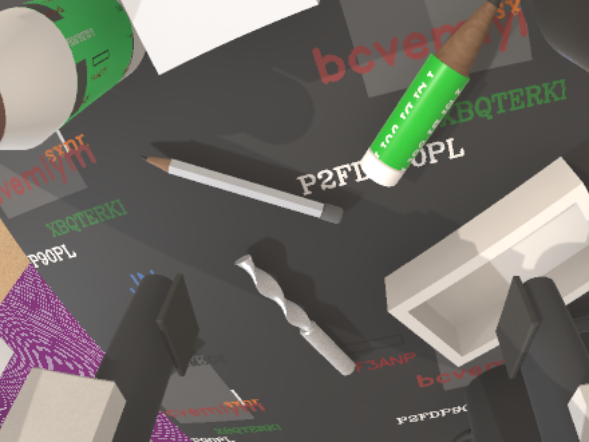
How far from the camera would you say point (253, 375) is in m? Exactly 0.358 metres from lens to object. 0.358 metres
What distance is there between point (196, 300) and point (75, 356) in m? 2.158 metres
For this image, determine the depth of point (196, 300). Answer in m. 0.311 metres
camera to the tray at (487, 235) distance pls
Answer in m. 0.231 metres
